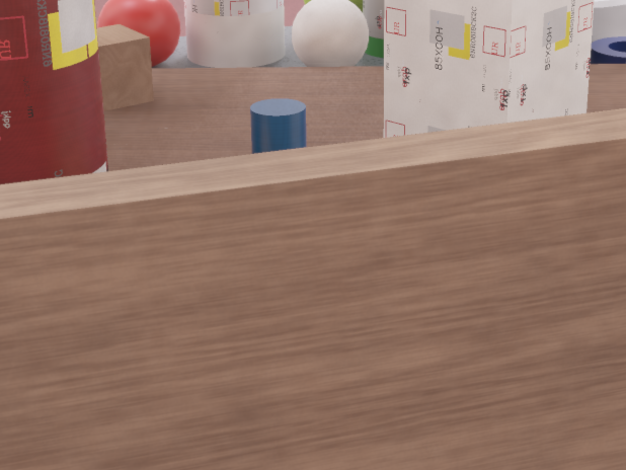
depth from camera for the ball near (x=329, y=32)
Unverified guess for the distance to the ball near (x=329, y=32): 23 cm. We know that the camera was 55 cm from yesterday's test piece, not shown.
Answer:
94 cm
